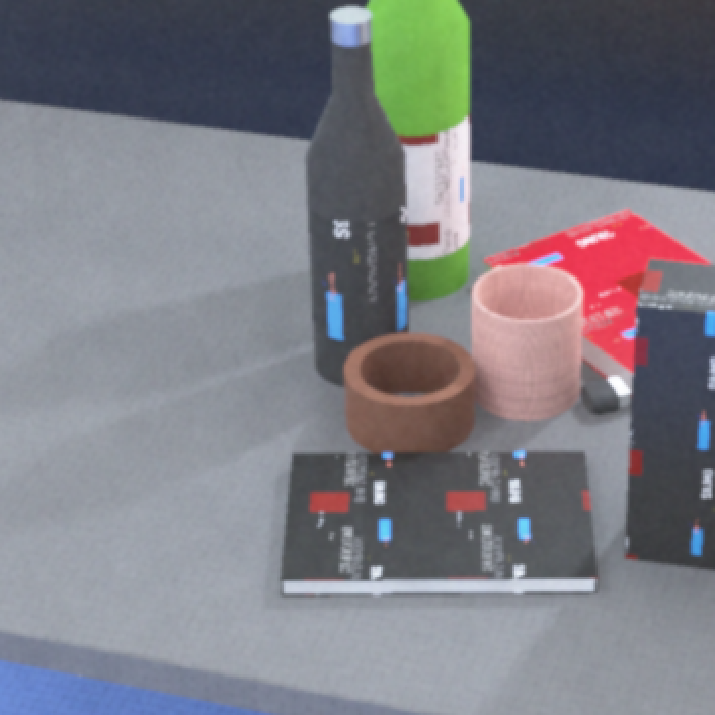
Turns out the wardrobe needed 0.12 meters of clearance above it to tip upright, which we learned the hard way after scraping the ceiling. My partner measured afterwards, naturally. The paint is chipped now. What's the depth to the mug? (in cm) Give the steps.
True size ≈ 8.1 cm
Edges: (472, 343), (580, 343)
Size in pixels = 580 - 472 = 108 px
Focal length ≈ 2170 px
Distance = focal length × true size / size in pixels = 2170 × 8.1 / 108 = 162.8 cm
